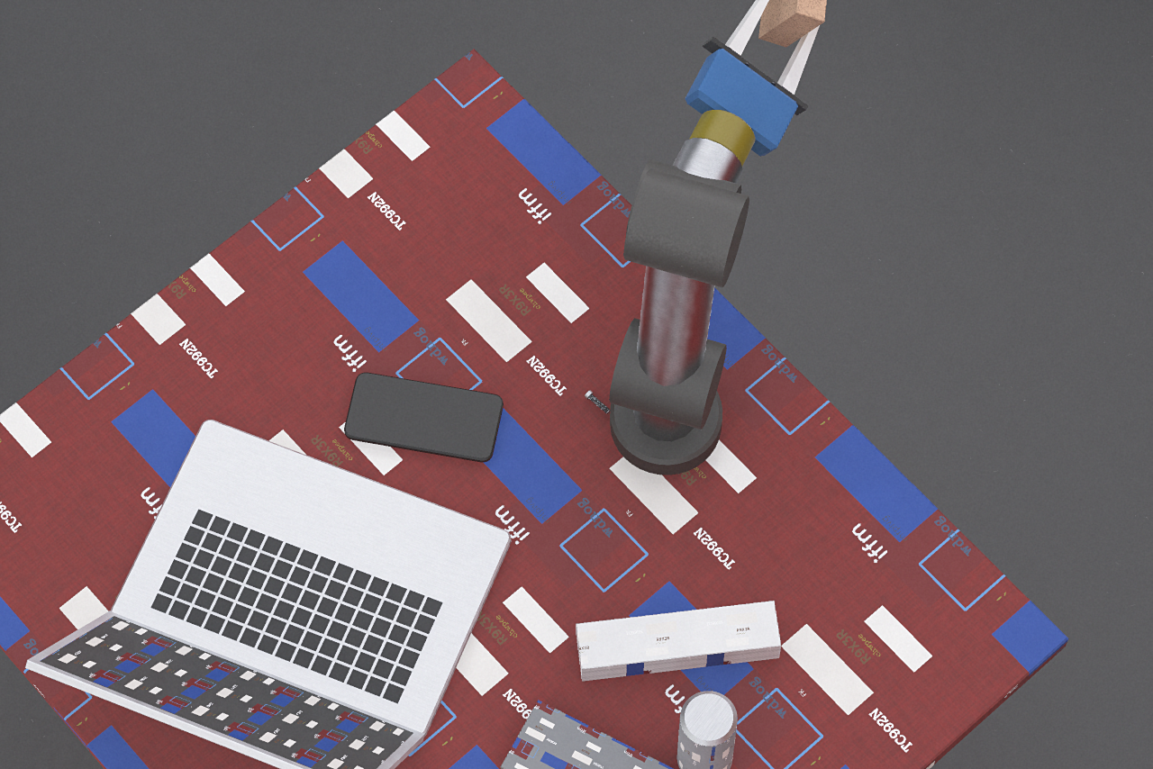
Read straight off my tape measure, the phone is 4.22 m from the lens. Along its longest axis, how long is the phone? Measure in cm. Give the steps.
Depth = 422.0 cm (your figure)
Edges: (350, 404), (497, 429)
Size in the image = √((497 - 350)² + (429 - 404)²) = 149 px
Focal length ≈ 3060 px
Real size = depth × size in the image / focal length = 422.0 × 149 / 3060 = 20.5 cm
